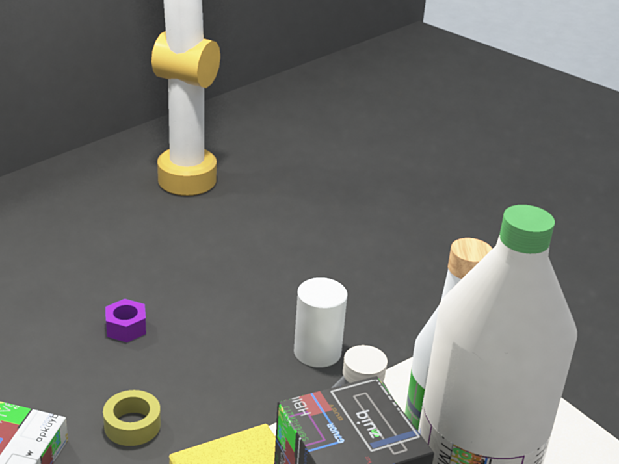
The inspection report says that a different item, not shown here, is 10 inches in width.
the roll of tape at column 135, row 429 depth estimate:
32 inches.
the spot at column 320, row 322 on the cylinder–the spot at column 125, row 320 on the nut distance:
8 inches.
